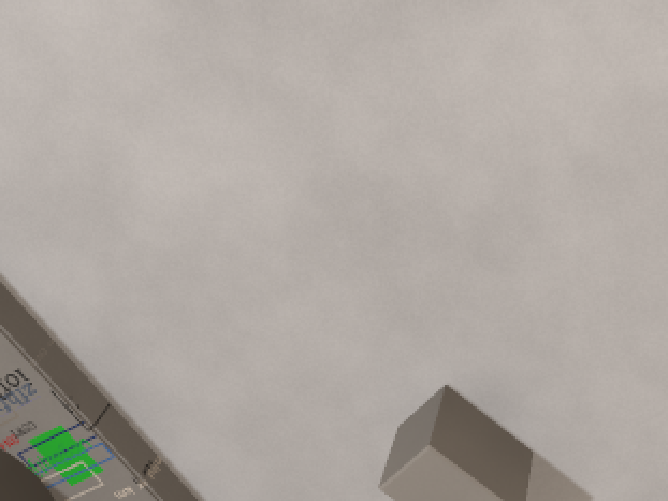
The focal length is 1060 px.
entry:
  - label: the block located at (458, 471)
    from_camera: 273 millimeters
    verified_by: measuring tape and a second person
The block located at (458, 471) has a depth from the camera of 273 millimeters.
